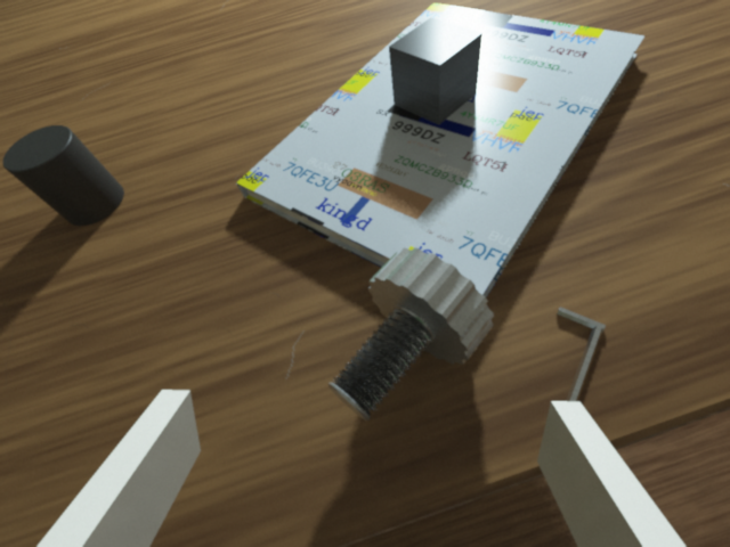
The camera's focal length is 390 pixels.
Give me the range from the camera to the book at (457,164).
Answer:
16.9 centimeters
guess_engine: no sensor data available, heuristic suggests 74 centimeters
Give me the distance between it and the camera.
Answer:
16.9 centimeters
